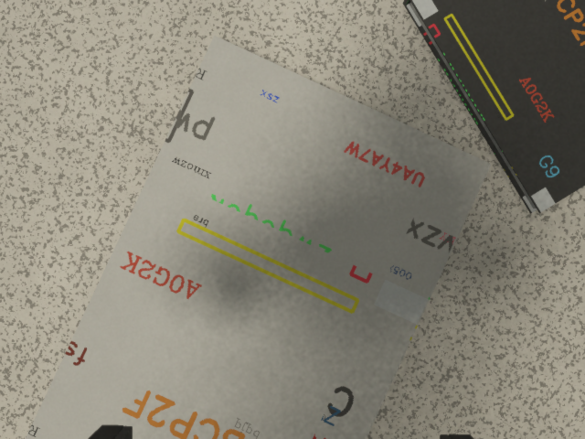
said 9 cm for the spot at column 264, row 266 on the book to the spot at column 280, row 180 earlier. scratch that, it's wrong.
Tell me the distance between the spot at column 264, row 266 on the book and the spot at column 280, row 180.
4 cm
